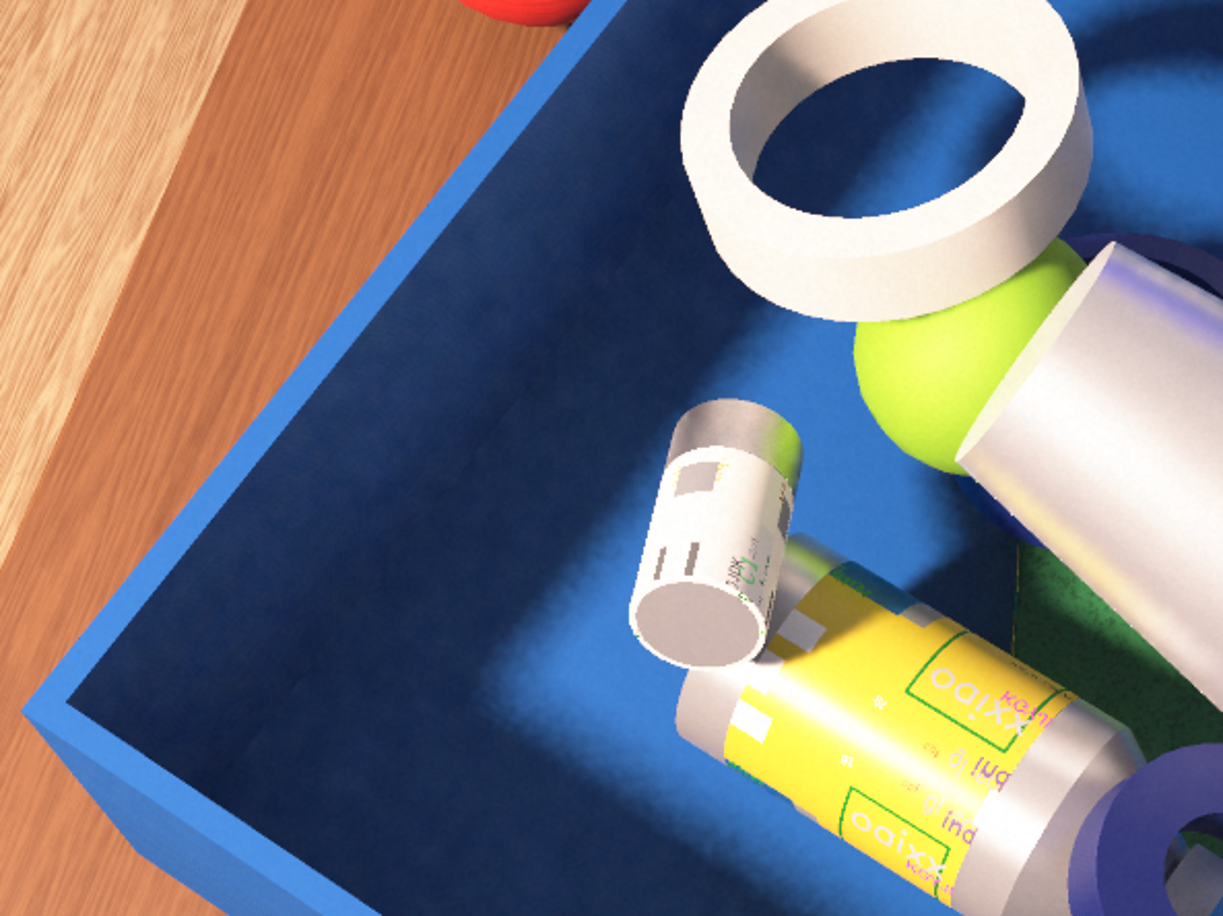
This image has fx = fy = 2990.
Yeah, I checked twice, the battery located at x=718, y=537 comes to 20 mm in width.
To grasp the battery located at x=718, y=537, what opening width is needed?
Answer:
20 mm.
